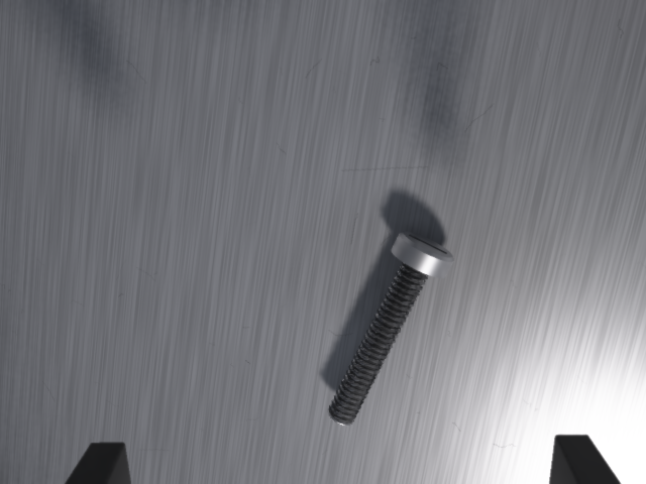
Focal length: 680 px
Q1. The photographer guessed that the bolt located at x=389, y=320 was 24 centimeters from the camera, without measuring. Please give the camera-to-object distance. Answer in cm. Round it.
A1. approx. 21 centimeters

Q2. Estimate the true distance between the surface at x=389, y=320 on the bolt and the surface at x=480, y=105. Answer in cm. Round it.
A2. approx. 7 centimeters

